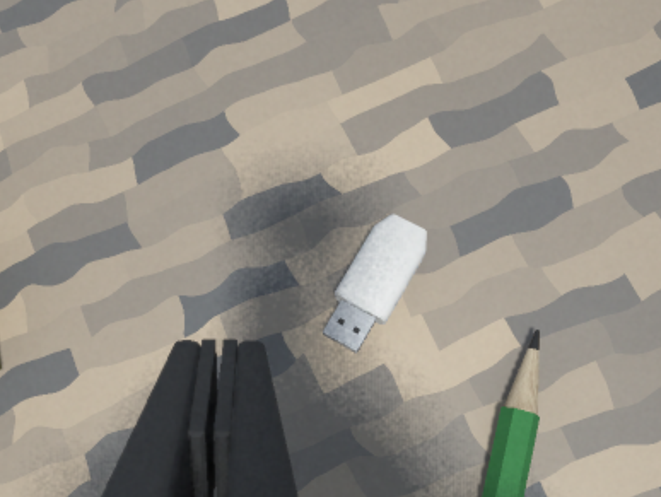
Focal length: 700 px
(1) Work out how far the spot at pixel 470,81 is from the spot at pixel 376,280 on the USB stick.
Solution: 79mm.
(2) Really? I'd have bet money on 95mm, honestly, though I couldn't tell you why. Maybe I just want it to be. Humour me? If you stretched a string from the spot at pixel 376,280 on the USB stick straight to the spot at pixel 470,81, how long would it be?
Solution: 79mm.
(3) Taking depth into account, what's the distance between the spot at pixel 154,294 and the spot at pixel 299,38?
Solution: 104mm.
